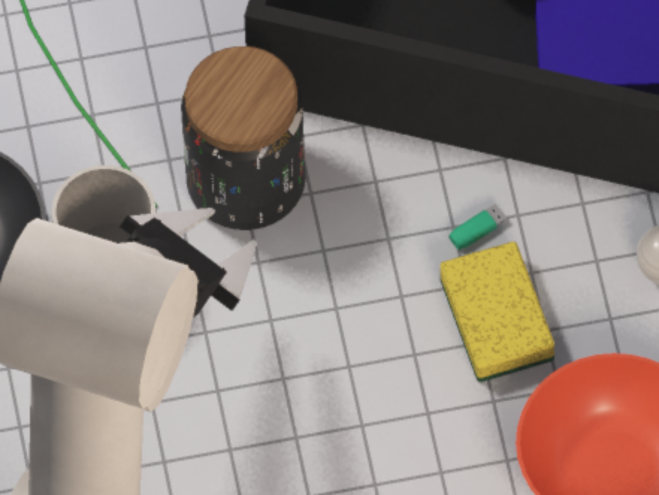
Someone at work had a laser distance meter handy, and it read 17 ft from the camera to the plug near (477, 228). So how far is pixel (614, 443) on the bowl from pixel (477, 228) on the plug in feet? I get 0.6 ft.
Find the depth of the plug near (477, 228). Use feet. That's 17 ft.
